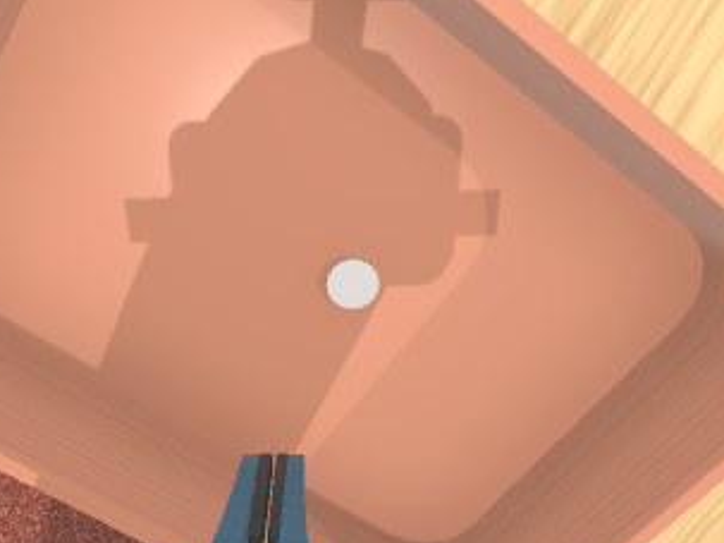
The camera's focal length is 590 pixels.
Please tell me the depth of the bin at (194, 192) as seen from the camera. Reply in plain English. It's roughly 19.6 centimetres from the lens.
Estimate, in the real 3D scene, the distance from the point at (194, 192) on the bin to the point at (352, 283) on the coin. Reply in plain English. Roughly 6.3 centimetres in a straight line.
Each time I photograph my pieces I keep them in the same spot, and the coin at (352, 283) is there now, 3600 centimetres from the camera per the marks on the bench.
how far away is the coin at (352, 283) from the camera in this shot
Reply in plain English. That 3600 centimetres doesn't fit this picture. I'd estimate 21 centimetres.
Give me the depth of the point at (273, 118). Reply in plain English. It's 19.1 centimetres away.
